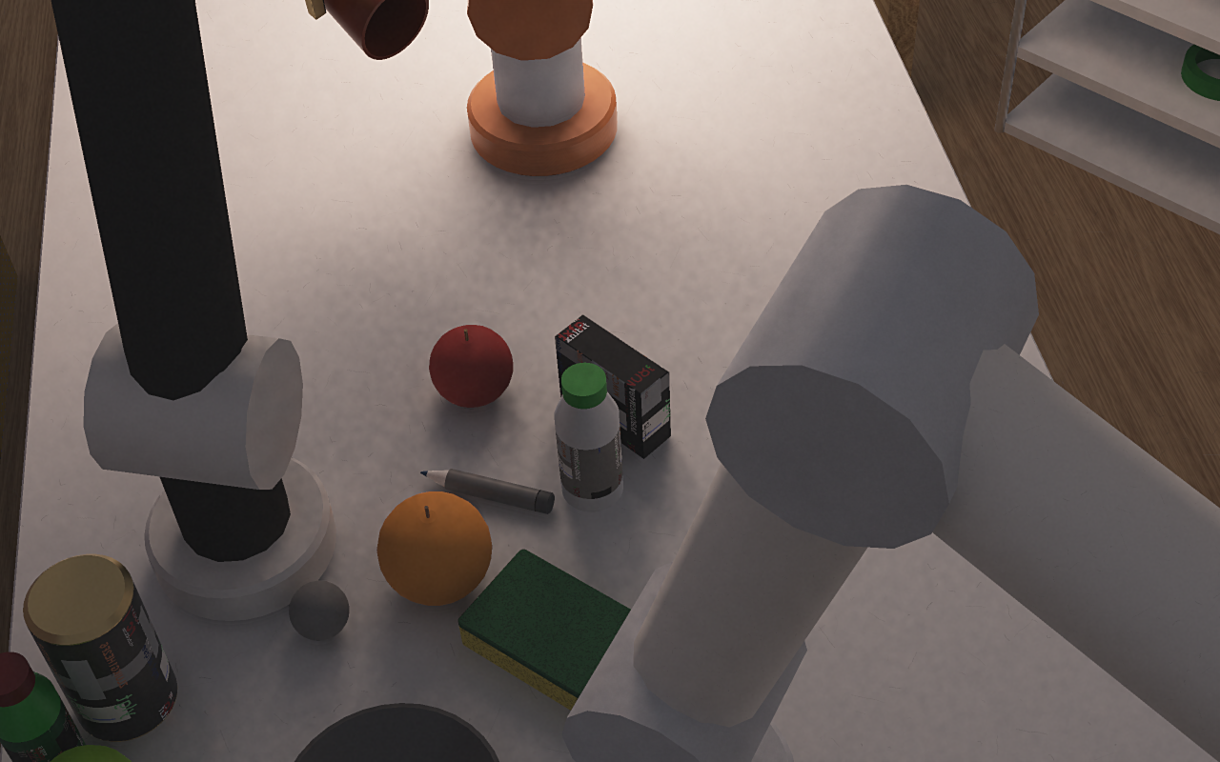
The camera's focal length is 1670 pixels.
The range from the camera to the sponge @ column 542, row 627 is 109 cm.
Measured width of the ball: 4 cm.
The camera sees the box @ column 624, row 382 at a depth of 121 cm.
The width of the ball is 4 cm.
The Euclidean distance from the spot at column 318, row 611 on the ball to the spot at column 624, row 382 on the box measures 27 cm.
